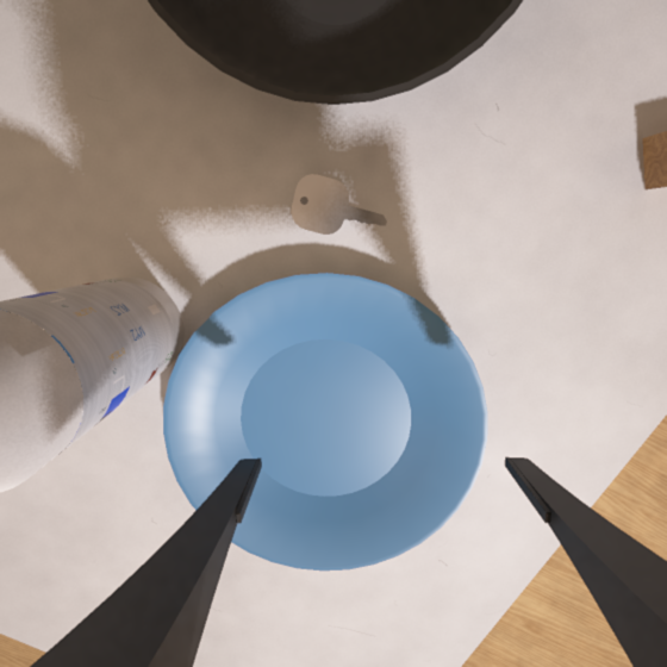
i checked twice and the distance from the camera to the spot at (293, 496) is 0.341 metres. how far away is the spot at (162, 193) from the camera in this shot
about 0.292 metres
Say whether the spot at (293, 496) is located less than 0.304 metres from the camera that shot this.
no
